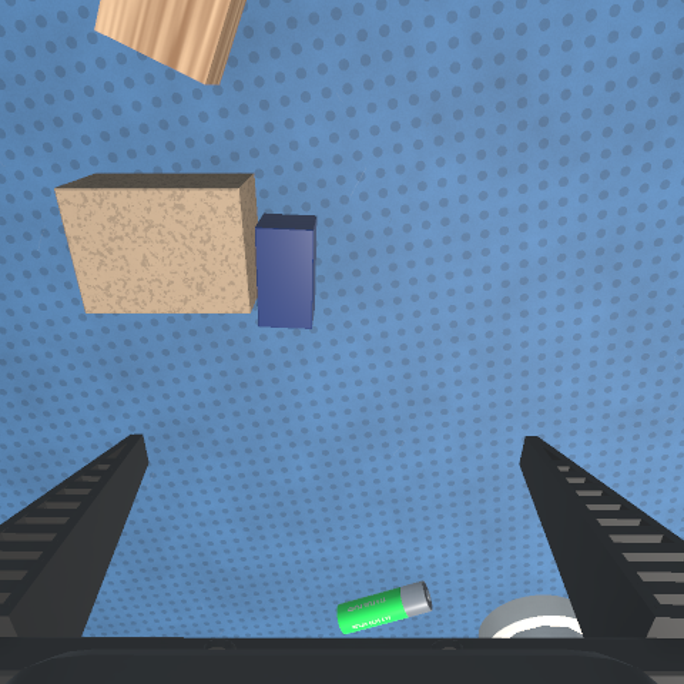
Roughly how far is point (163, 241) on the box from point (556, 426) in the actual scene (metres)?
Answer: About 0.254 metres, straight-line.
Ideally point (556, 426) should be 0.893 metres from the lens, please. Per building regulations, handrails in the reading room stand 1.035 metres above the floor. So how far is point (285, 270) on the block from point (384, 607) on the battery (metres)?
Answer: Straight line: 0.273 metres.
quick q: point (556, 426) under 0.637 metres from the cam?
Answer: yes
